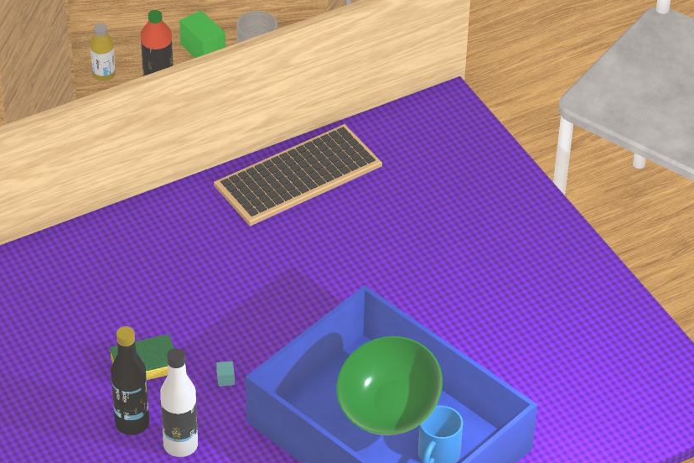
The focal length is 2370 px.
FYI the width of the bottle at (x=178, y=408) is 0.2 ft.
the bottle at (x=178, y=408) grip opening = 0.2 ft
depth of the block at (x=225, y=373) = 14.4 ft
